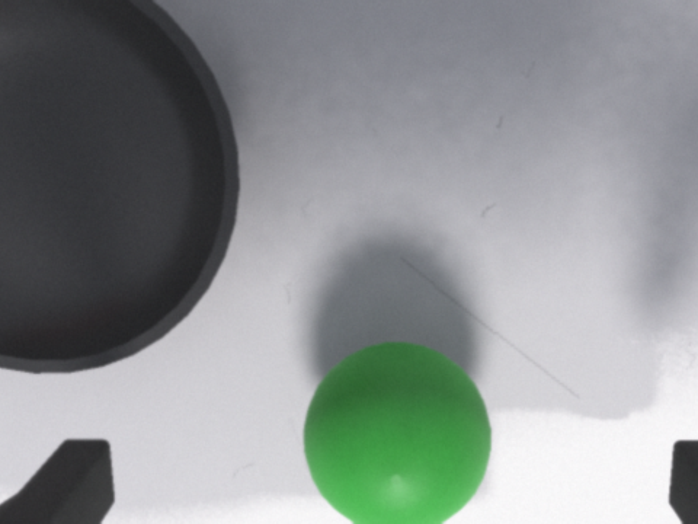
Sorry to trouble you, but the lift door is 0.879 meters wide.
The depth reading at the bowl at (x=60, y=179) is 0.178 meters.
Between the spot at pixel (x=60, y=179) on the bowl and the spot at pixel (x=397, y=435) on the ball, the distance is 0.094 meters.
